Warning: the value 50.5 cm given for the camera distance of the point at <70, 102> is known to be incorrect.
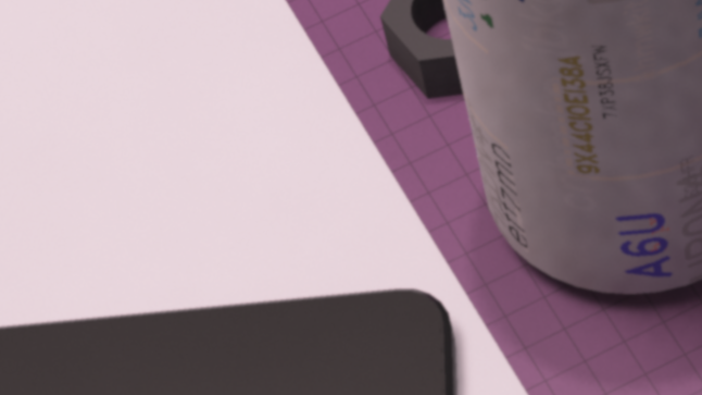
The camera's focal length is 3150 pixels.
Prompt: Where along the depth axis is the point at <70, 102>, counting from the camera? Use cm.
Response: 67.2 centimetres

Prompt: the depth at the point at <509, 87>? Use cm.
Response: 57 centimetres

